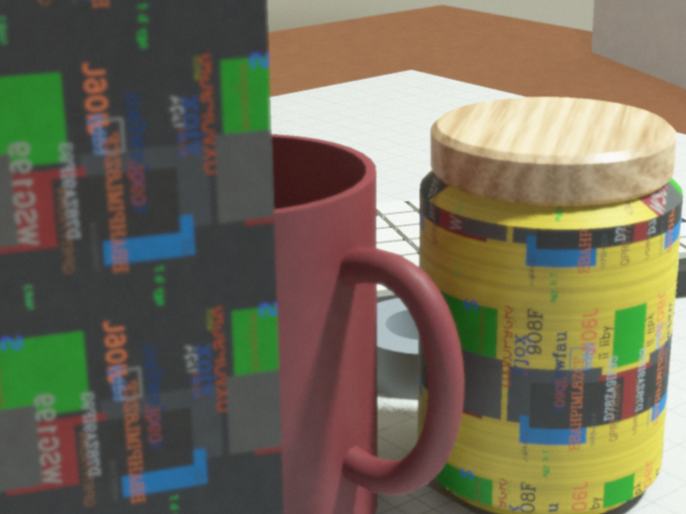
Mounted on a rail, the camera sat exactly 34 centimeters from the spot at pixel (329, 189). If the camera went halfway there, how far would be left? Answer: Going by the figure you gave, it's 17 centimeters.
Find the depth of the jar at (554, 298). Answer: It's 30.9 centimeters away.
